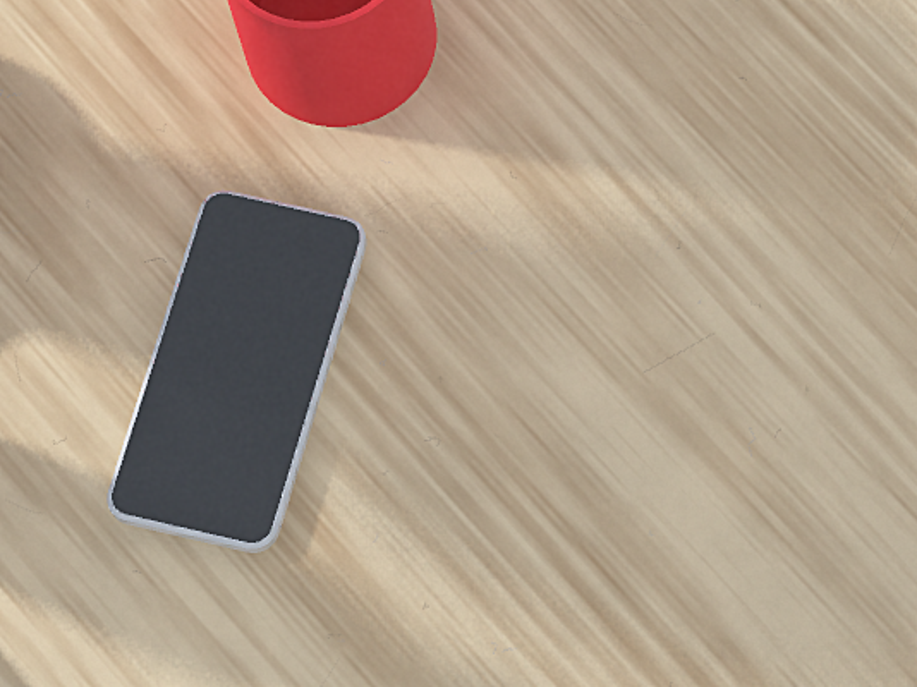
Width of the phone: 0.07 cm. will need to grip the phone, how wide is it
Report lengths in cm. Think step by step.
0.07 cm can't be right, so I'll go by the picture.
Distance ≈ 172.3 cm
Edge pixels: (154, 345), (320, 395)
Size in the image = sqrt((320 - 154)^2 + (395 - 345)^2) = 173 px
Focal length ≈ 4370 px
Physical size = distance * size in the image / focal length = 172.3 * 173 / 4370 = 6.8 cm
